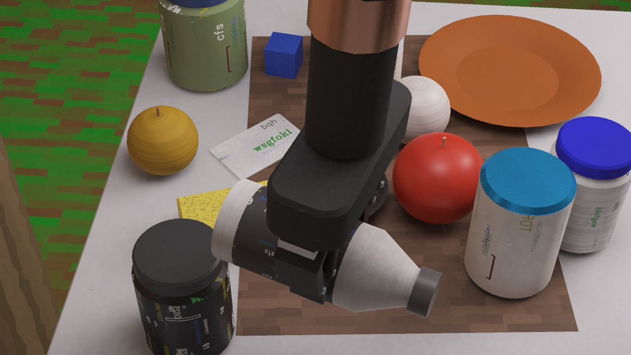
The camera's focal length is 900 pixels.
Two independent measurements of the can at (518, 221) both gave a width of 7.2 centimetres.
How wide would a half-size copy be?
3.6 centimetres
